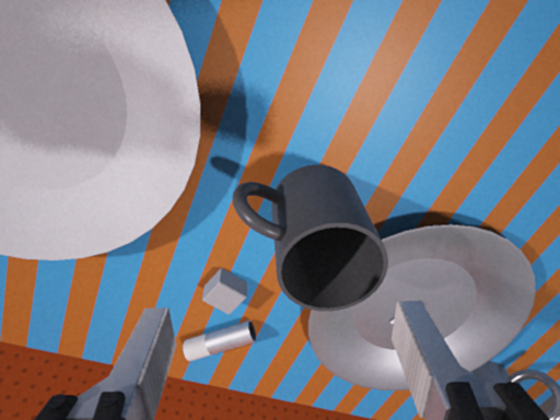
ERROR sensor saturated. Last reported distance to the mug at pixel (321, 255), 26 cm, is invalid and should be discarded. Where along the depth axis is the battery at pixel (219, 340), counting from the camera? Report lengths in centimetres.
~36.4 centimetres

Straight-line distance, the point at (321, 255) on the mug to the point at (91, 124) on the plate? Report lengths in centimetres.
~19.8 centimetres

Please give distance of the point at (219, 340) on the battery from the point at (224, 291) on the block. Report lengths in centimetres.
~6.7 centimetres

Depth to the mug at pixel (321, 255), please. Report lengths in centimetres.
~30.6 centimetres

